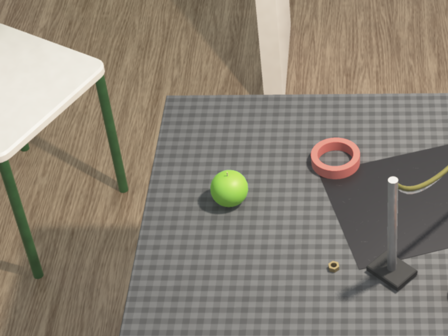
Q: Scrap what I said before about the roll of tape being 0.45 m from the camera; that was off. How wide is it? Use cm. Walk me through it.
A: Distance from the camera ≈ 235.5 cm
Edges: (311, 158), (359, 158)
Span in pixels = 359 − 311 = 48 px
Focal length ≈ 1130 px
Actual span = distance from the camera × span in pixels ÷ focal length = 235.5 × 48 ÷ 1130 = 10.0 cm
